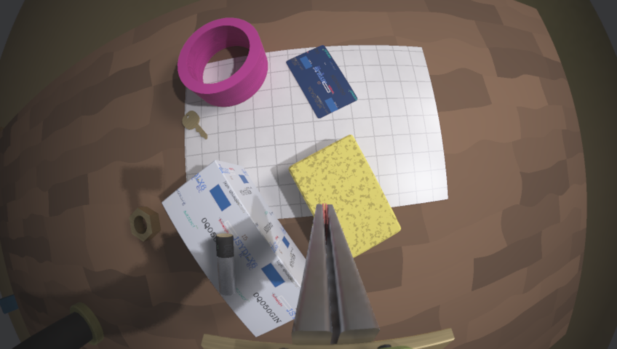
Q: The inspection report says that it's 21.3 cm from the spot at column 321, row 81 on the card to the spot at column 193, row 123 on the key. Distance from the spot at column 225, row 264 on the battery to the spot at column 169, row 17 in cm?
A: 48.7
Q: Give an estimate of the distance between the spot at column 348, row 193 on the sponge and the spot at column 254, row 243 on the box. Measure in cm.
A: 13
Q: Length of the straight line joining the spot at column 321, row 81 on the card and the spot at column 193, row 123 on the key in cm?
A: 21.3
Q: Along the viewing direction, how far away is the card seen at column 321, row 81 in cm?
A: 35
